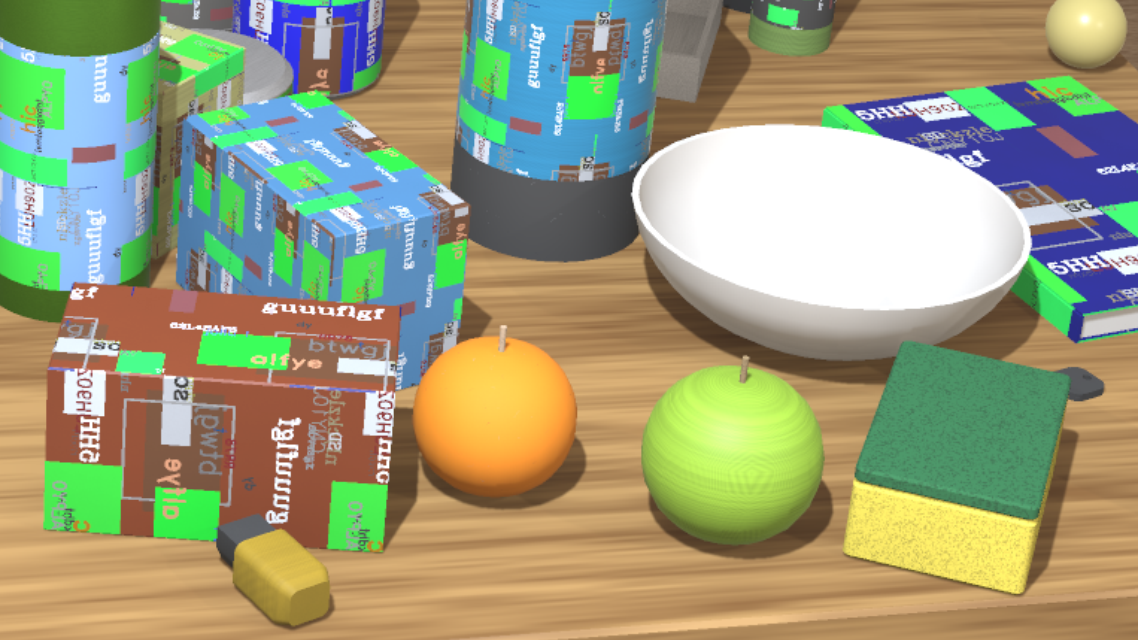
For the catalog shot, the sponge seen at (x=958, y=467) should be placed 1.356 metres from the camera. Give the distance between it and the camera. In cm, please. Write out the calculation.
Physical span ≈ 7.0 cm
Opposite edges: (864, 444), (1048, 486)
Span in the image = √((1048 - 864)² + (486 - 444)²) = 189 px
Focal length ≈ 2890 px
Distance from the camera = focal length × physical span / span in the image = 2890 × 7.0 / 189 = 107.0 cm
